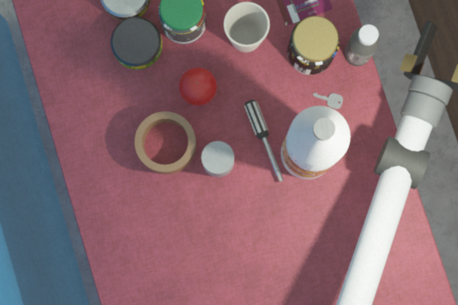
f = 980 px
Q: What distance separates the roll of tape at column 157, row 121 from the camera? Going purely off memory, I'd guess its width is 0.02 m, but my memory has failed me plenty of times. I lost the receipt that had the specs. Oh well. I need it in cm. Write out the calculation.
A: Actual span ≈ 10.3 cm
Endpoints: (143, 120), (188, 164)
Apparent span = √((188 - 143)² + (164 - 120)²) = 63 px
Depth = focal length · actual span / apparent span = 980 · 10.3 / 63 = 160.2 cm
